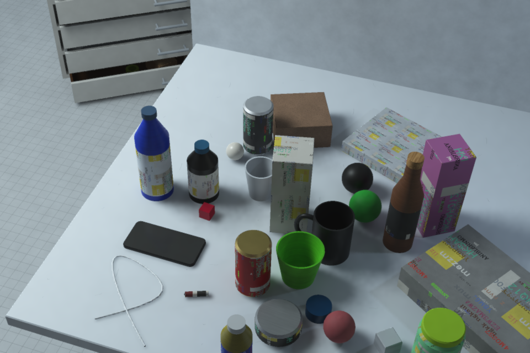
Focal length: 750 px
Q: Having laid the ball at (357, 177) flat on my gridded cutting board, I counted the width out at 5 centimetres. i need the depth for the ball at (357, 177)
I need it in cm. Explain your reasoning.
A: Real size ≈ 5.0 cm (as stated)
Edges: (342, 181), (372, 173)
Size in the image = √((372 − 342)² + (181 − 173)²) = 31 px
Depth = focal length × real size / size in the image = 750 × 5.0 / 31 = 121.0 cm
